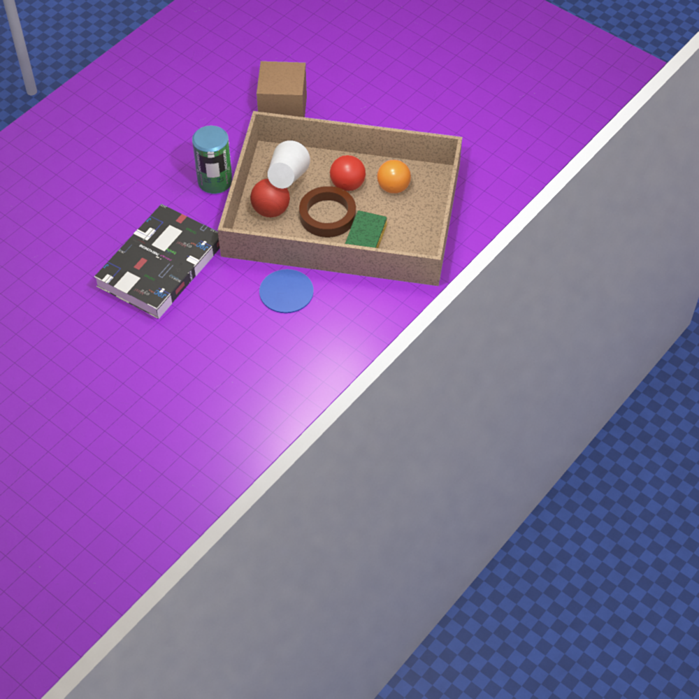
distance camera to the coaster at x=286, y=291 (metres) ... 2.51
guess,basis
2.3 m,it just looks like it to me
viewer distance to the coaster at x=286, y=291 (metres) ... 2.51
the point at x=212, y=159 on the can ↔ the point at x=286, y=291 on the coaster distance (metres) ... 0.28
